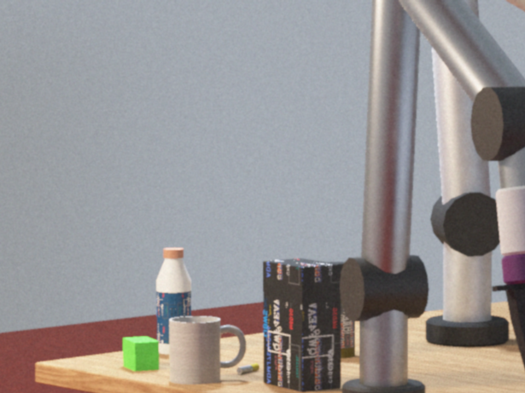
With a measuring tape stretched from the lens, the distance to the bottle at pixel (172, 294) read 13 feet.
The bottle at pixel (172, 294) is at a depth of 13 feet.
